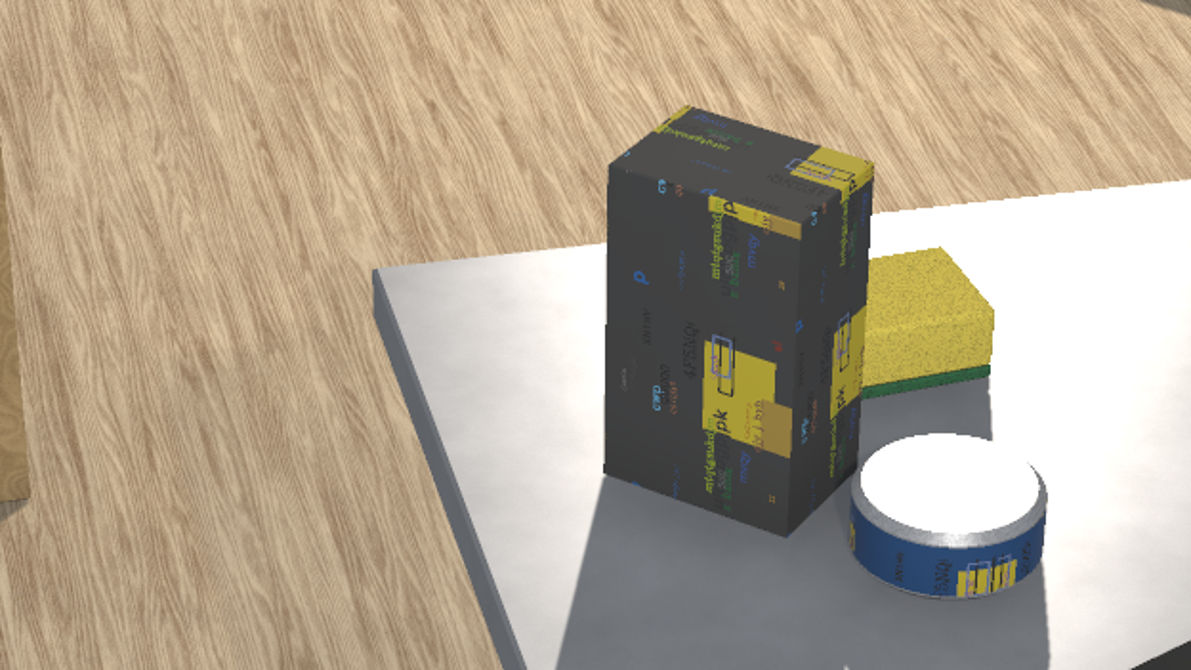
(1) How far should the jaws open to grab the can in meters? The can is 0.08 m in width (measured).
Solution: 0.08 m
